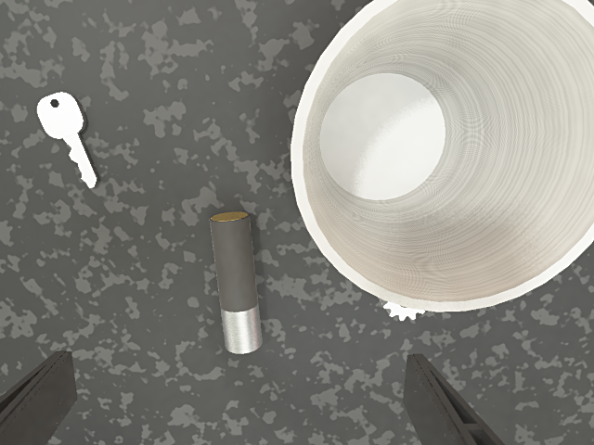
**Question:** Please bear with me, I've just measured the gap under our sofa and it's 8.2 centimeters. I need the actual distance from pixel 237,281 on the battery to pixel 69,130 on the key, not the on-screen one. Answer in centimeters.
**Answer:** 10.1 centimeters

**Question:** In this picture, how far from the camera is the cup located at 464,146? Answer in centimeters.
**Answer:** 17.7 centimeters

